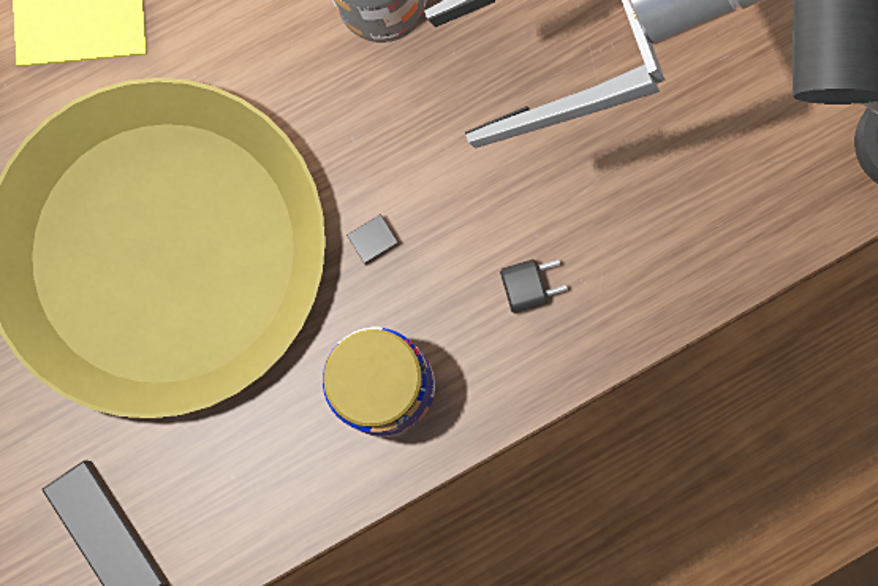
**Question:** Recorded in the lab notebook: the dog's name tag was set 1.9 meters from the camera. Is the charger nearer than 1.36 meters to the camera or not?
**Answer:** no

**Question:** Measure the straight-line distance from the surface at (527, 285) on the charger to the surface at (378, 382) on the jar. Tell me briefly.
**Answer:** Just about 0.15 meters.

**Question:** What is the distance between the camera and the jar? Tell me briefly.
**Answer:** Somewhere near 1.75 meters.

